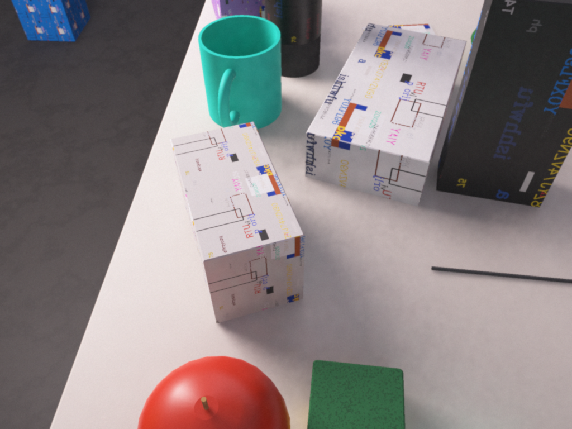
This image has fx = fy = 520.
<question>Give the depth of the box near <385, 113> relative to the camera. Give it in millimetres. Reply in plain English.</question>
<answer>Close to 451 mm.</answer>
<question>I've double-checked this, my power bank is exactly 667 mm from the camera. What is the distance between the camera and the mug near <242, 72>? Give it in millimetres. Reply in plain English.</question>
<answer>Close to 468 mm.</answer>
